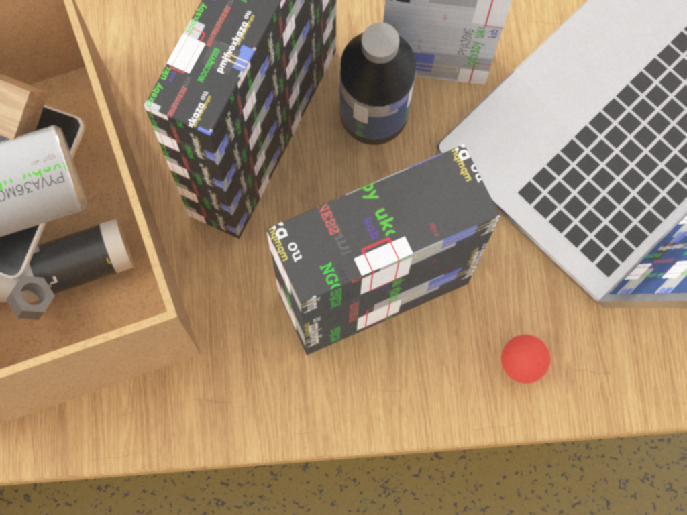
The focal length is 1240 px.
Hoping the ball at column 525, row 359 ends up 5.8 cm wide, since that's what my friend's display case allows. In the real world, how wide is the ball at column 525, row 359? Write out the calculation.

Depth ≈ 106.7 cm
Opposite edges: (501, 359), (550, 359)
Size in the image = 550 - 501 = 49 px
True size = depth × size in the image / focal length = 106.7 × 49 / 1240 = 4.2 cm
